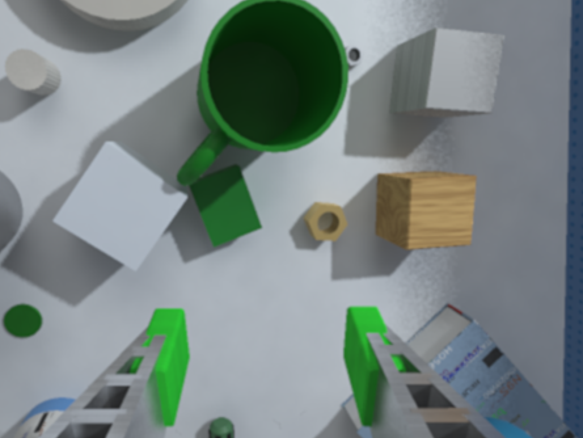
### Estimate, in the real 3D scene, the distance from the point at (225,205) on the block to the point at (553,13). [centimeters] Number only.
28

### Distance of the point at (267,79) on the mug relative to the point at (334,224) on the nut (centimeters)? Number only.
11.3

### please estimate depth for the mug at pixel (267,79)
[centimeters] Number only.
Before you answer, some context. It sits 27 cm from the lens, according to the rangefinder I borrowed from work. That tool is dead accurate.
27

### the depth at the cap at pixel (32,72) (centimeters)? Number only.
21.3

